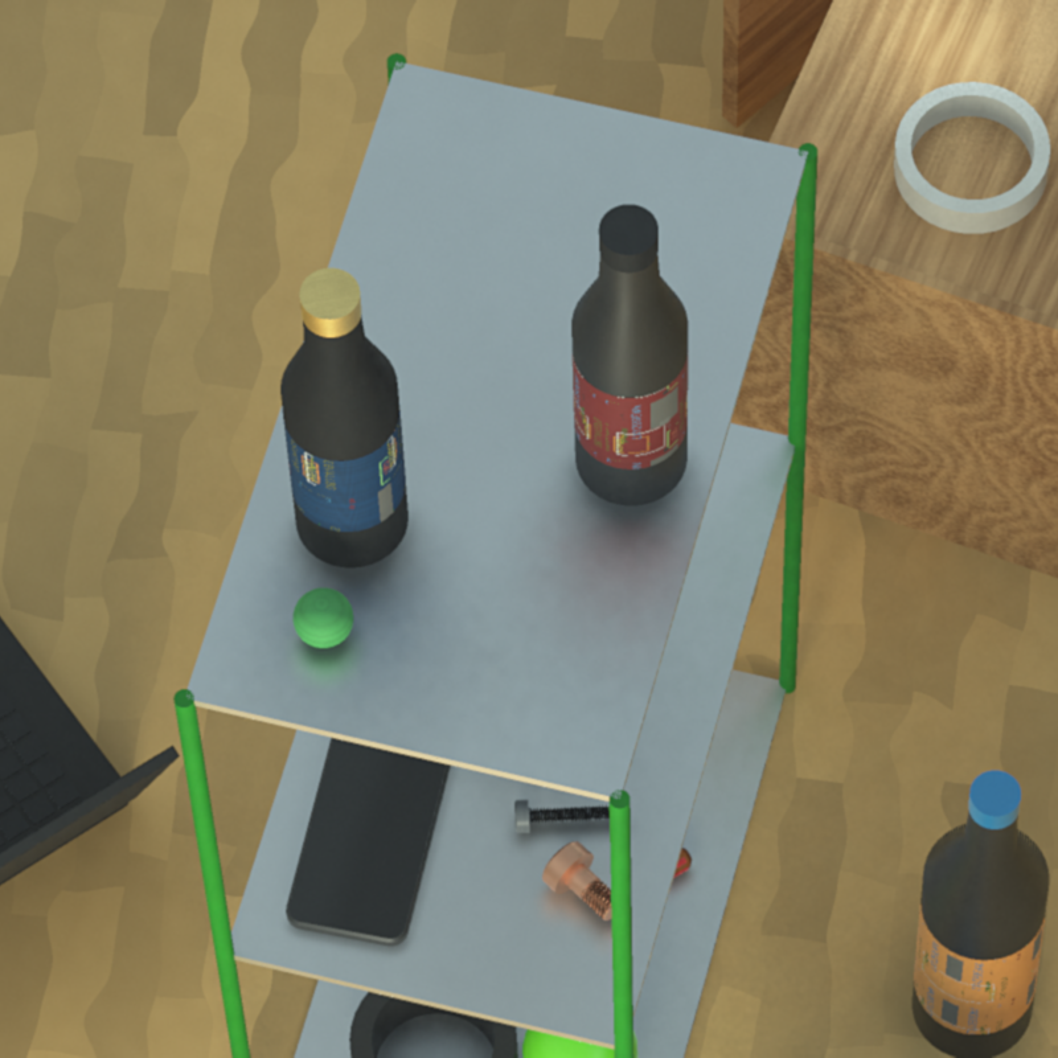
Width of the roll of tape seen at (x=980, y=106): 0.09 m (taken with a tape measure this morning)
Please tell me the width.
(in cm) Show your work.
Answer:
Physical span = 9.0 cm (your figure)
So the width is 9.0 cm.
